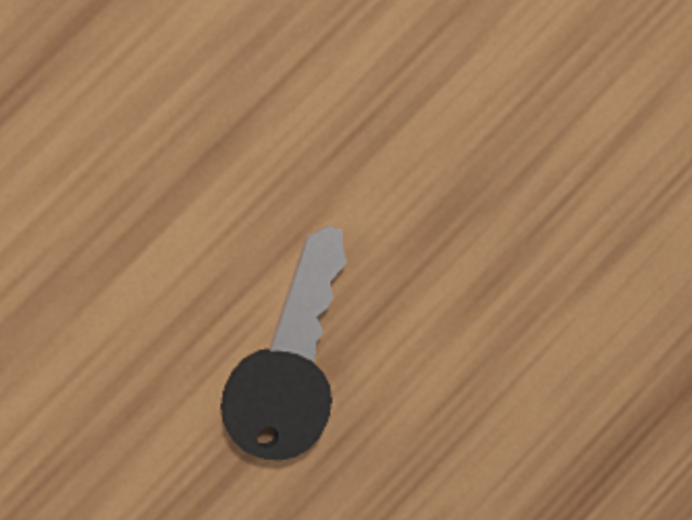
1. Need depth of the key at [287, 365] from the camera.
18.2 centimeters.
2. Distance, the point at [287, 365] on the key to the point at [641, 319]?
7.2 centimeters.
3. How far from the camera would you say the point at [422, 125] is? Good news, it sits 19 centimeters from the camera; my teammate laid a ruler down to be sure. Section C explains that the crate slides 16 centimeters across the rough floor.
19 centimeters.
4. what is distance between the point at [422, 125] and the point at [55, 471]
9.2 centimeters.
